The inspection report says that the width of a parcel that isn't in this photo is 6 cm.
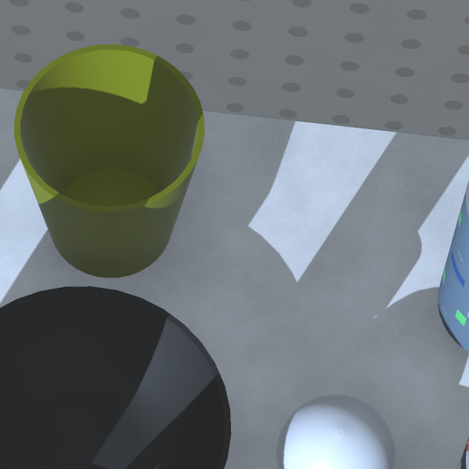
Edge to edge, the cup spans 9 cm.
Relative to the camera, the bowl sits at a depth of 119 cm.
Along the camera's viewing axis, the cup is 124 cm out.
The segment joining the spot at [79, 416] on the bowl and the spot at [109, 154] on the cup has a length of 14 cm.
